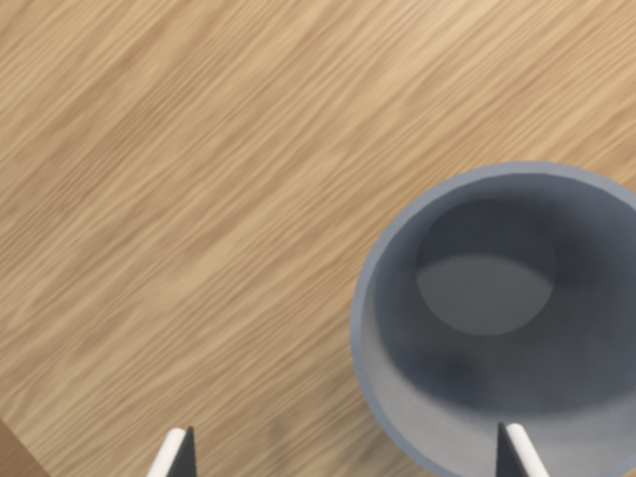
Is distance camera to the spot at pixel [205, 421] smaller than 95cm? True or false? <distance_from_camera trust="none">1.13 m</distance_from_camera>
true
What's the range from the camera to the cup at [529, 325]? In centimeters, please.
23.8cm
